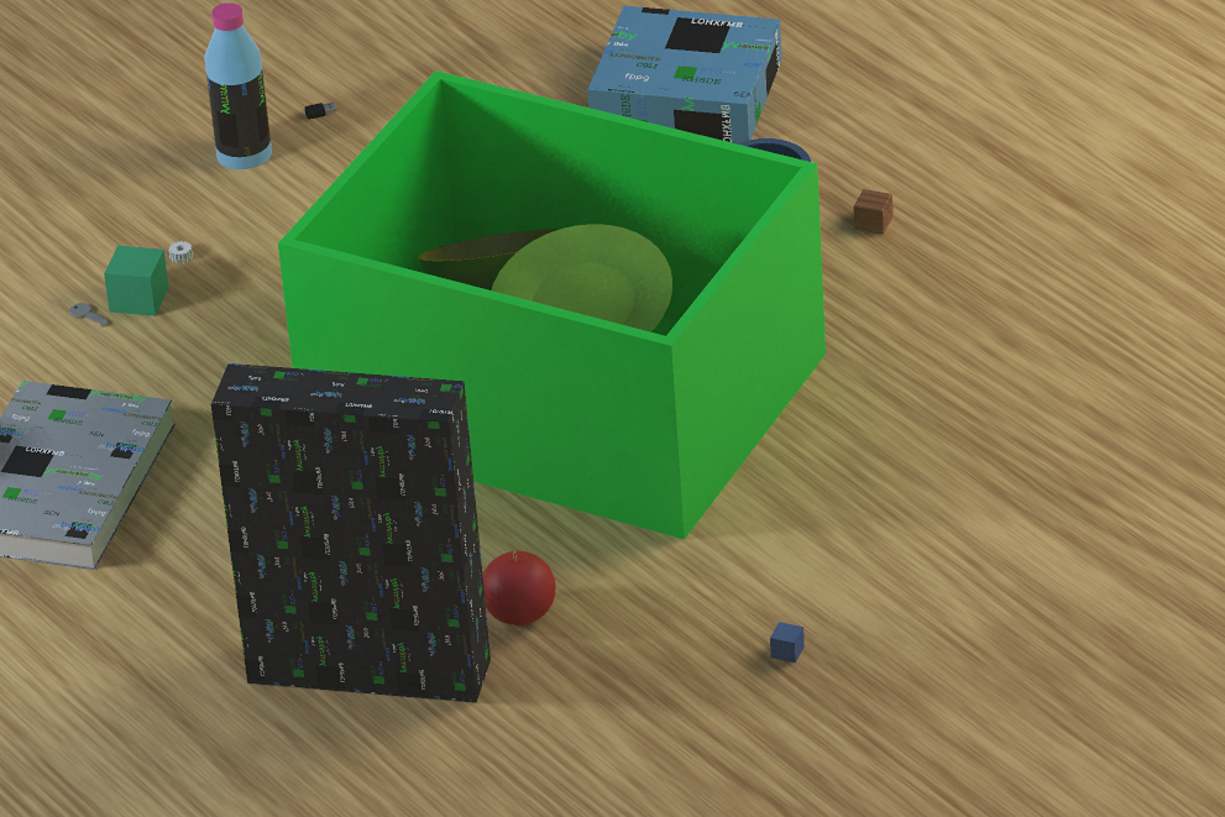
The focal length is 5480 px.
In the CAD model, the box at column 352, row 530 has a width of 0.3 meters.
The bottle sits 7.4 meters from the camera.
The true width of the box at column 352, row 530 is 0.3 meters.
